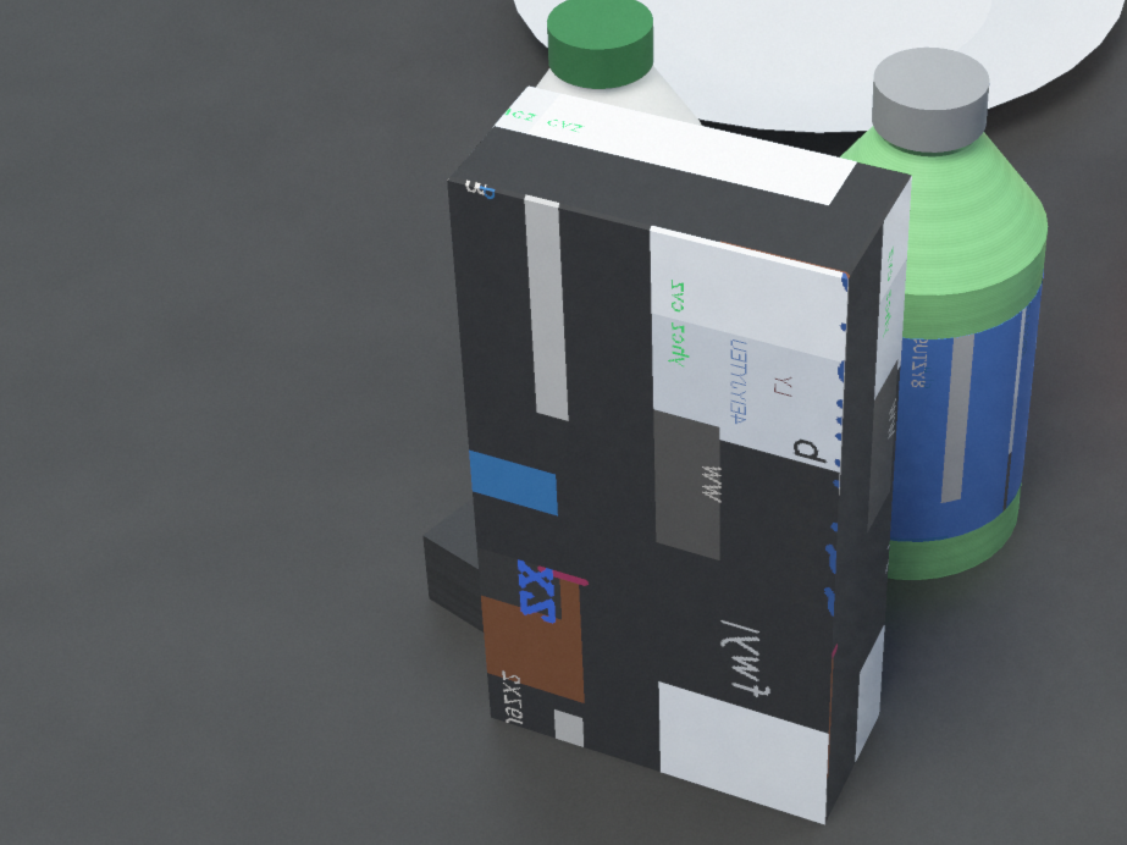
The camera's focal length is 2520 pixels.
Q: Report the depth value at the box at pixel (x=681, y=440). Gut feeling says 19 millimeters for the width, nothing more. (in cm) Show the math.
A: Physical span ≈ 10.4 cm
Endpoints: (469, 442), (893, 468)
Span in pixels = √((893 − 469)² + (468 − 442)²) = 425 px
Depth = focal length × physical span / span in pixels = 2520 × 10.4 / 425 = 61.7 cm
